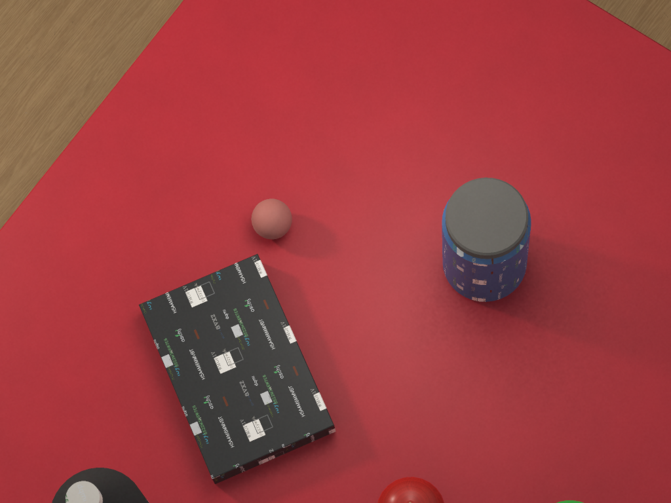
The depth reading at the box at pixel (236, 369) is 6.8 feet.
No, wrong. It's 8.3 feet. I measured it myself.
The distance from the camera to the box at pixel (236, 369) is 8.3 feet.
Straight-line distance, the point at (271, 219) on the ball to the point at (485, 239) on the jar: 1 foot.
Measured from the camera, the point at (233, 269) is 8.4 feet away.
